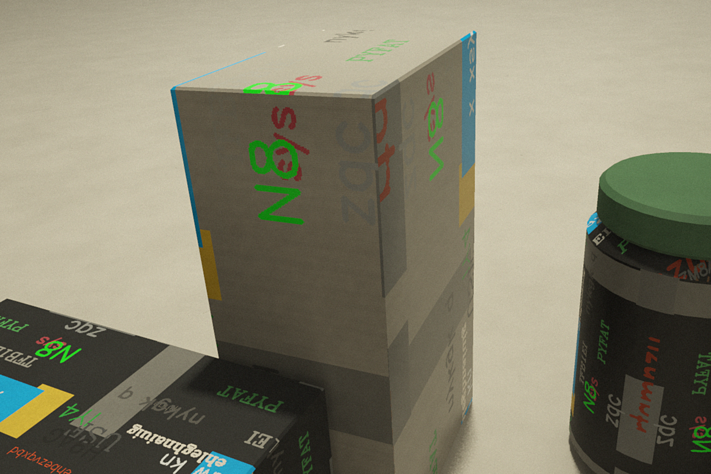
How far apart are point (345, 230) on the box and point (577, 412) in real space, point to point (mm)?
144
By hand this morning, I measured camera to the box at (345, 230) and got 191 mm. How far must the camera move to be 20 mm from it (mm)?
171
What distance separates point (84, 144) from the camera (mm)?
757
